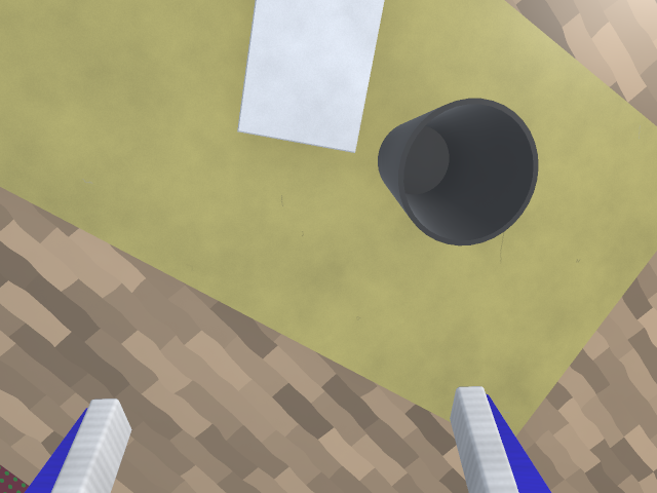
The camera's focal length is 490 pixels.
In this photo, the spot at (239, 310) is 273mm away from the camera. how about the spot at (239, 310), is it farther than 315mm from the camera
No
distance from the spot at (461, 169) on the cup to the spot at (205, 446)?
~218mm
